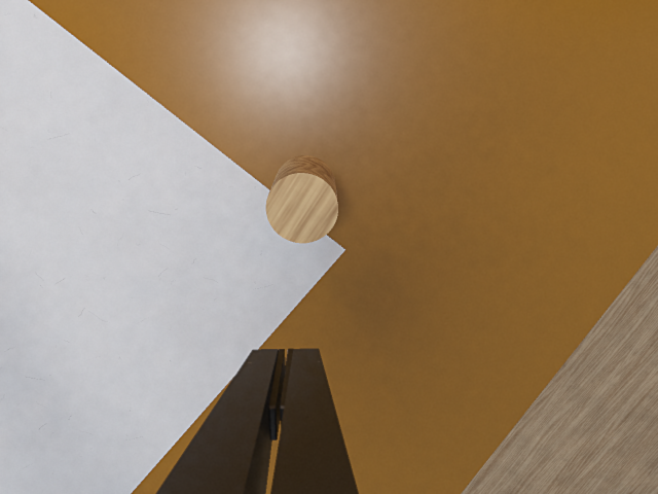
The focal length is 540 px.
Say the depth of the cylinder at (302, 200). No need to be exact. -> About 29 centimeters from the camera.
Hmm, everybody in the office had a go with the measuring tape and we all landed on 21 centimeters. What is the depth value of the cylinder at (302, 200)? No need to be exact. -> I'll go with the given 21 centimeters.
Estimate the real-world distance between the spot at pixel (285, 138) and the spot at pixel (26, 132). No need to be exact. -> Straight line: 12 centimeters.
